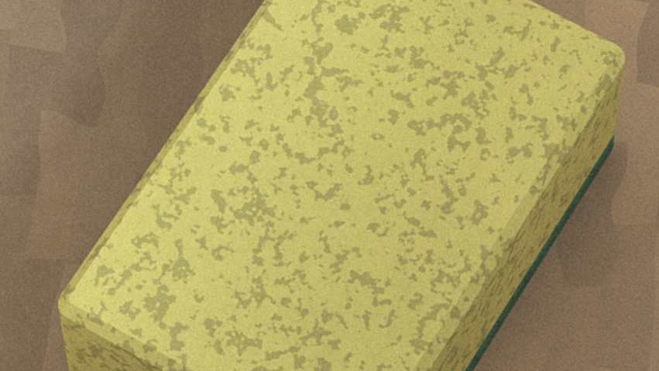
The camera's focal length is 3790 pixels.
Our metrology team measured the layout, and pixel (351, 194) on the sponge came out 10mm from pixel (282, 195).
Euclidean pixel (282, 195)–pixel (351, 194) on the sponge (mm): 10
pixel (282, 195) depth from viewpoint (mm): 544
